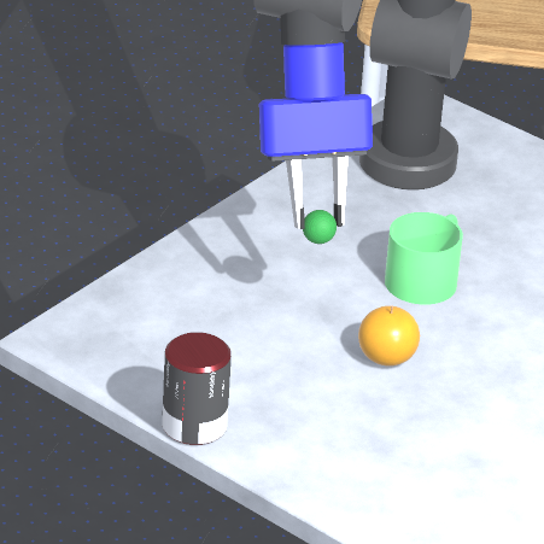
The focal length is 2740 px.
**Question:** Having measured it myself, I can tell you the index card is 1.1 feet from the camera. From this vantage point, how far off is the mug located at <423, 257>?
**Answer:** approximately 10.8 feet

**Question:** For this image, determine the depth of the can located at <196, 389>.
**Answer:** approximately 10 feet

